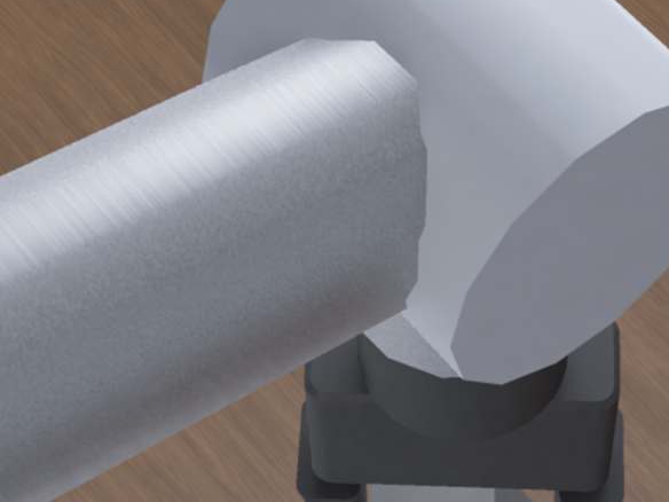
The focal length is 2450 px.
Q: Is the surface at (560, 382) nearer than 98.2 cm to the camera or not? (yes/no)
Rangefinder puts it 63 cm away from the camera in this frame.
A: Yes
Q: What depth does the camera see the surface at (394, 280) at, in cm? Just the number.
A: 51
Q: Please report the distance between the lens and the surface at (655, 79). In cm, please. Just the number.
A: 50.9
